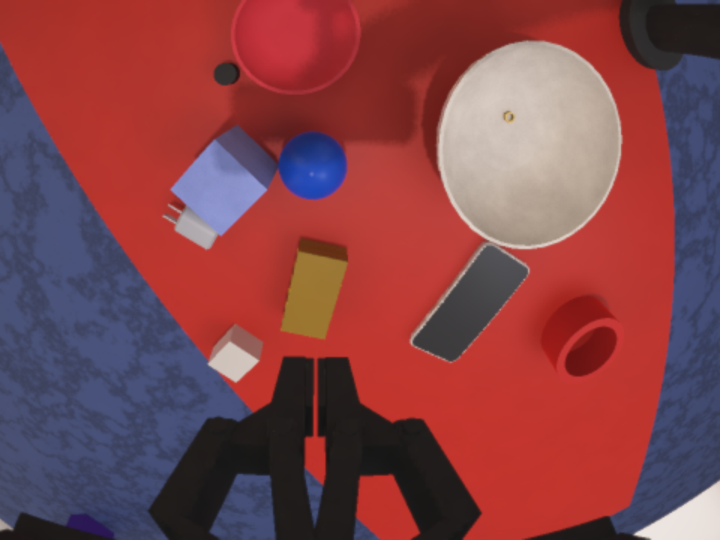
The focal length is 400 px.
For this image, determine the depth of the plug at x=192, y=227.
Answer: The depth is 33.7 centimeters.
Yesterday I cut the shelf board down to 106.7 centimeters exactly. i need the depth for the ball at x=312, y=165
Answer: Approximately 29.2 centimeters.
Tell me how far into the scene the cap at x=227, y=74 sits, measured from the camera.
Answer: That's 28.7 centimeters.
